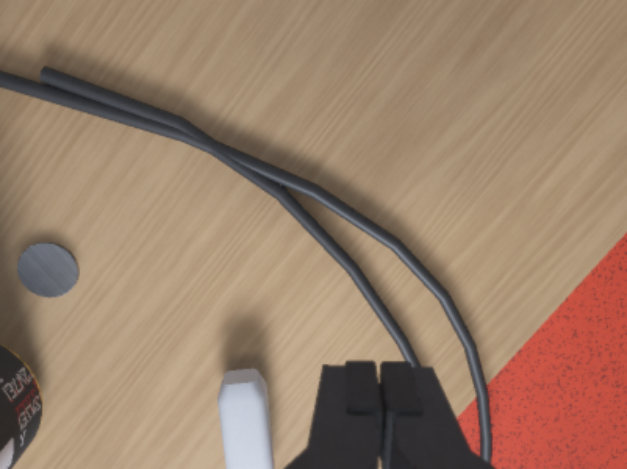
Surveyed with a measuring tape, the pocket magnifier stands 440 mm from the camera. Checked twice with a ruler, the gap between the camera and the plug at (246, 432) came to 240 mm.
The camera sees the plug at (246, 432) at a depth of 240 mm.
